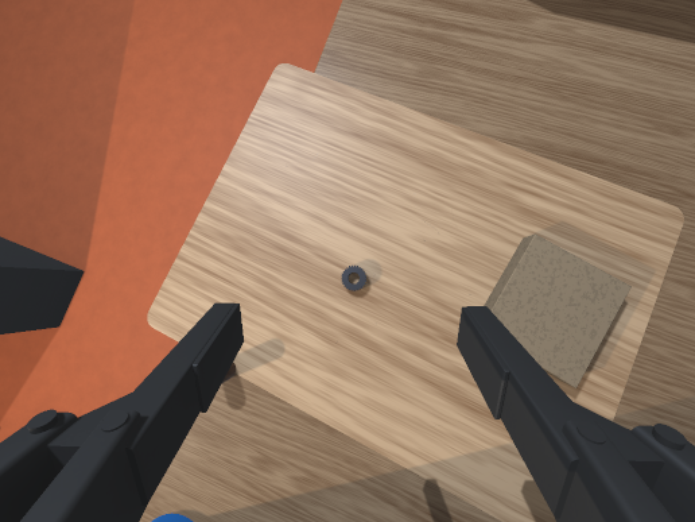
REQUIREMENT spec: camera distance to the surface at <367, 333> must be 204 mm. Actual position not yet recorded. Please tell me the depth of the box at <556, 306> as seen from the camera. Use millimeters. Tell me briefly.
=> About 339 mm from the camera.
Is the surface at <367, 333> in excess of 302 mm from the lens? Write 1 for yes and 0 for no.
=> 1
